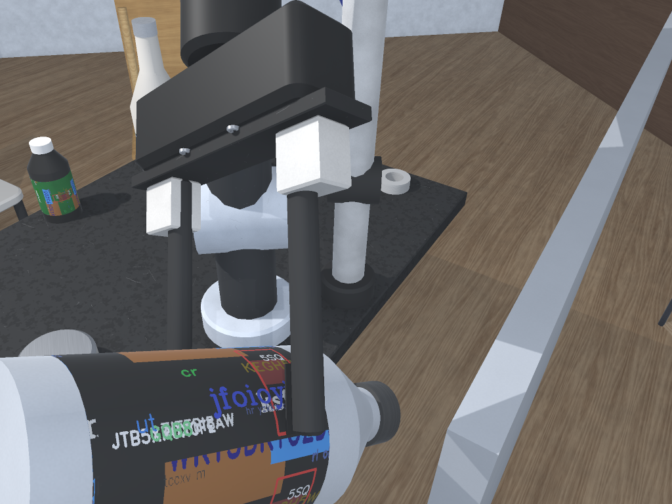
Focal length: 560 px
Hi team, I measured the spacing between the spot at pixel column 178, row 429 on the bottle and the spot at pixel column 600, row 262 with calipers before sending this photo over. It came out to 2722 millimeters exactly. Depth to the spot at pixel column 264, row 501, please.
The camera is 220 millimeters from the spot at pixel column 264, row 501.
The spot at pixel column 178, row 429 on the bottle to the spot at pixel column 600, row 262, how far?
It comes to 2722 millimeters.
